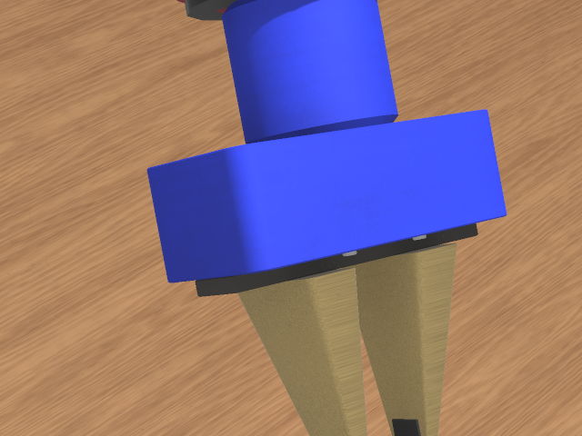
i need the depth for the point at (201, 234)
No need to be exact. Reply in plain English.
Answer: Roughly 17 in.
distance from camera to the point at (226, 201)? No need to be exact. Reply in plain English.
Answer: The depth is 16 in.
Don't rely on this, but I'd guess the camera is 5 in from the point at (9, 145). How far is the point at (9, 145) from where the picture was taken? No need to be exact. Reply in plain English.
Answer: Maybe 69 in.
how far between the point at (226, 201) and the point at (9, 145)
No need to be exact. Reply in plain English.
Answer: That's roughly 55 in.
